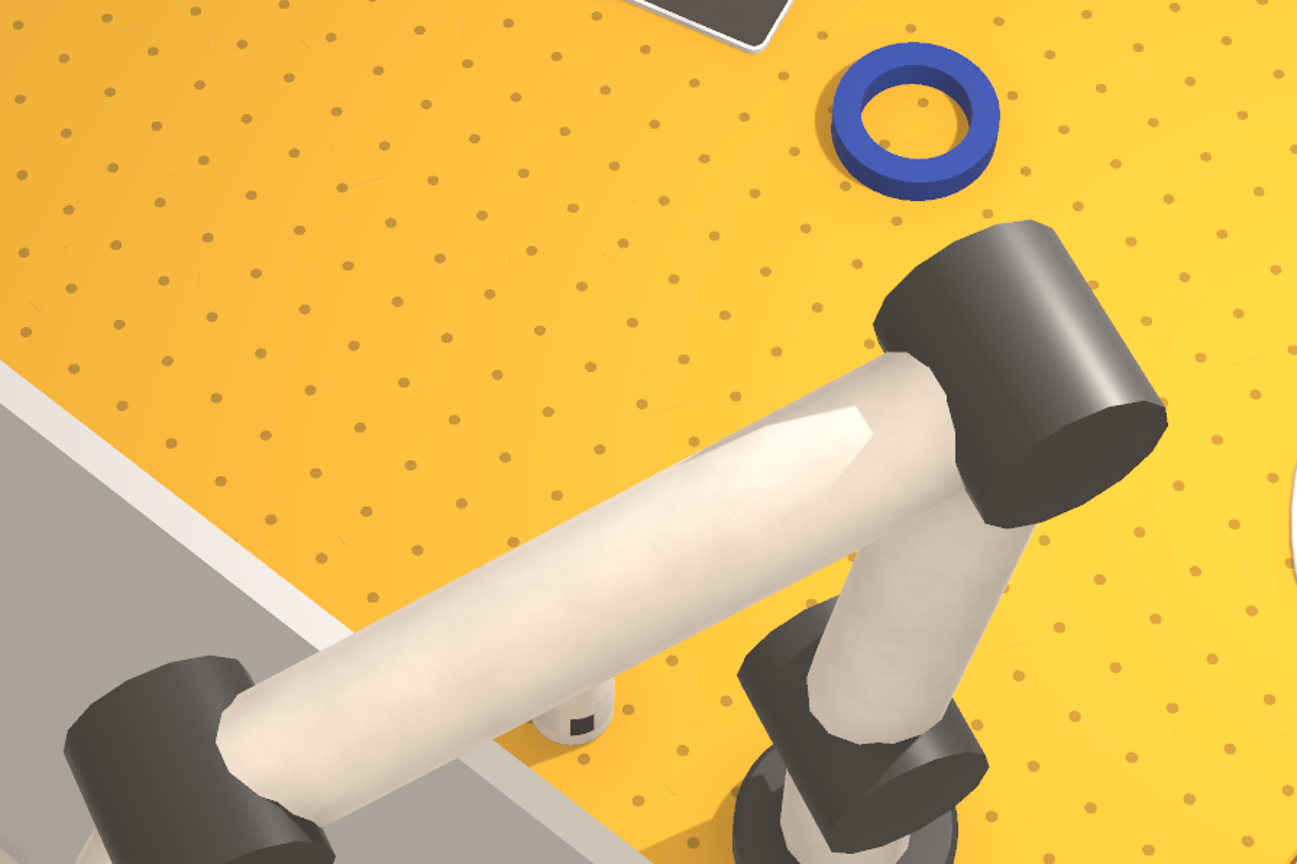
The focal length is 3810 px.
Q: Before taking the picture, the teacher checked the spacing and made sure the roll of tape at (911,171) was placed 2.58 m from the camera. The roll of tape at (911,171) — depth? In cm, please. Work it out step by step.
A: Depth ≈ 258.0 cm (as stated)
No estimate is needed, so the answer is 258.0 cm.
